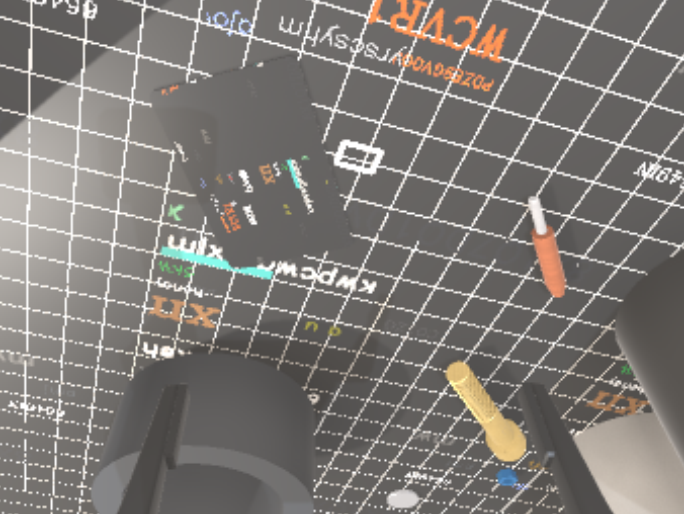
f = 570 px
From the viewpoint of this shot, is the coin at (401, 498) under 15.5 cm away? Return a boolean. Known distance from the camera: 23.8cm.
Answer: false
